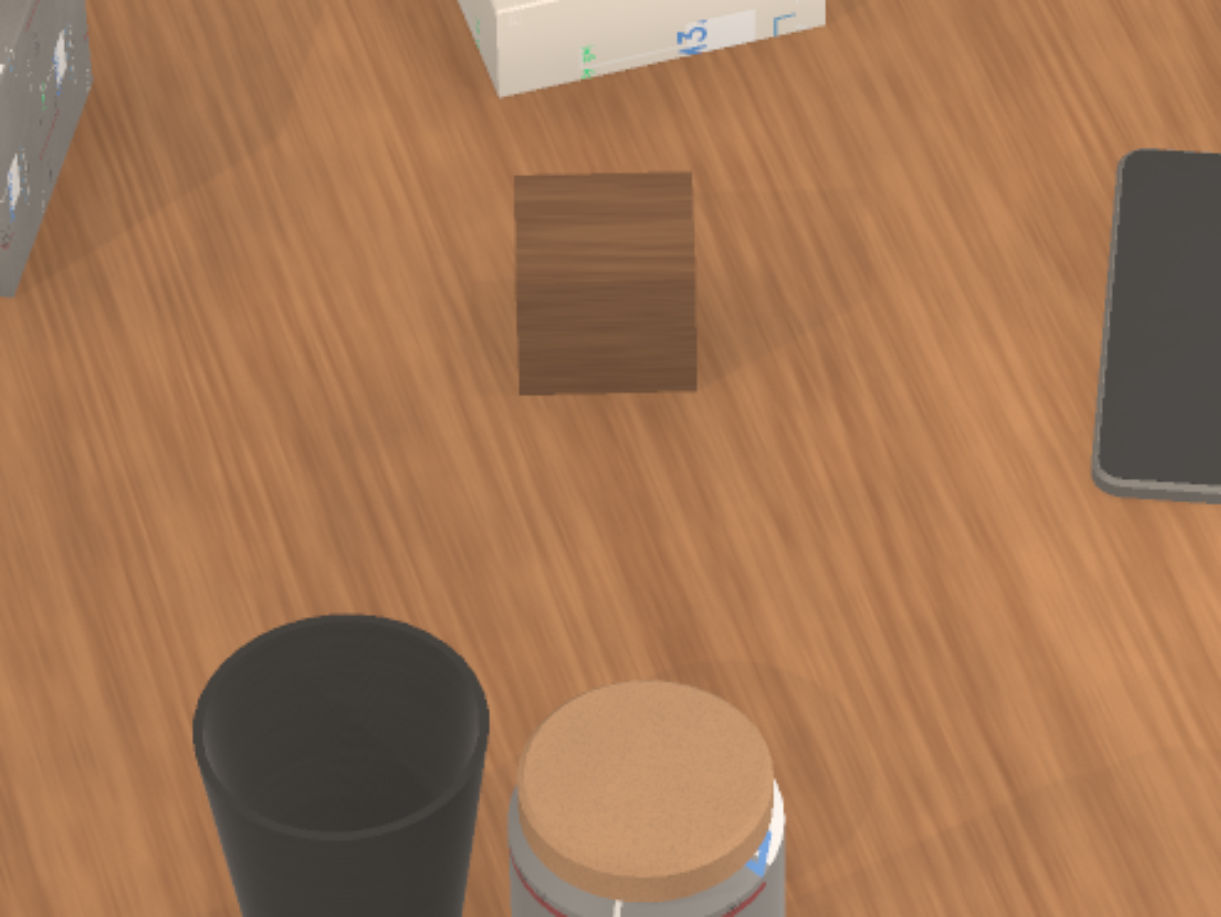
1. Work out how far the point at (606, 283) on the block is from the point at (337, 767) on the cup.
0.21 metres
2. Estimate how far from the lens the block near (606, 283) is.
2.09 metres
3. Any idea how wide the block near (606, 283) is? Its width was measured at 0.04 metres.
0.04 metres
